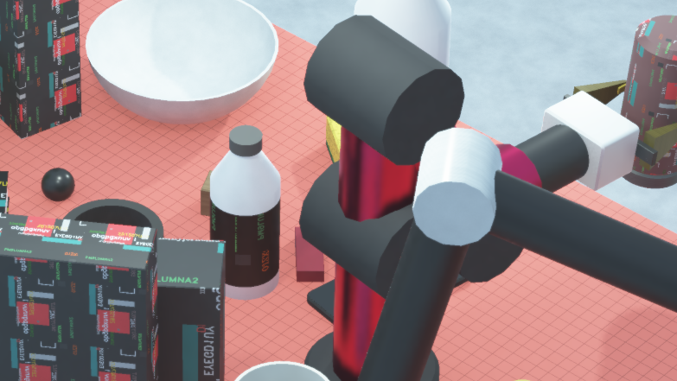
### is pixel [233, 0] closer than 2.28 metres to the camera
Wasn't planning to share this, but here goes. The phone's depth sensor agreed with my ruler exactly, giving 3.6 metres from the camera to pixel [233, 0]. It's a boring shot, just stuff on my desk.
no

